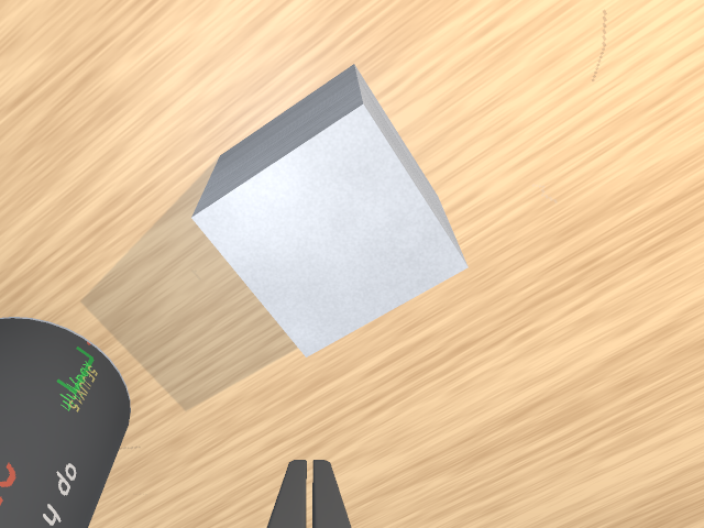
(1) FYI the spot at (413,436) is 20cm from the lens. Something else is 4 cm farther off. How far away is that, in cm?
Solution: 24 cm
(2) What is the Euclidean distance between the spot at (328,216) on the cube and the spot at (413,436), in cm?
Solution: ~10 cm
